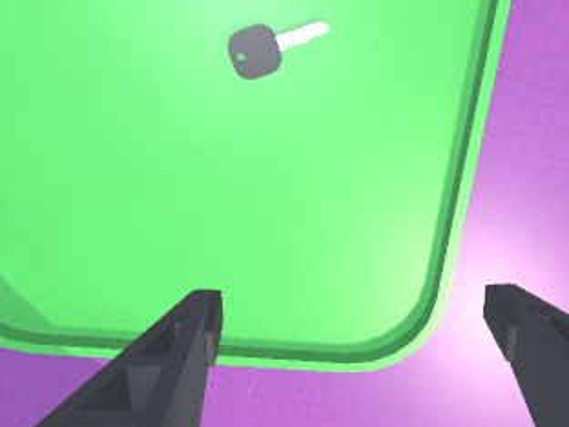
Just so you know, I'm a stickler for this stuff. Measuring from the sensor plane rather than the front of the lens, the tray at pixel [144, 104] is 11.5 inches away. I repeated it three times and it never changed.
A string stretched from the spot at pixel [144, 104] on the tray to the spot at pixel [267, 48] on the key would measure 2.5 inches.
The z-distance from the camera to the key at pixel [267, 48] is 11.1 inches.
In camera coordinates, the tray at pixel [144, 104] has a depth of 11.5 inches.
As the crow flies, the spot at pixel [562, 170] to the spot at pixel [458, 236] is 2.5 inches.
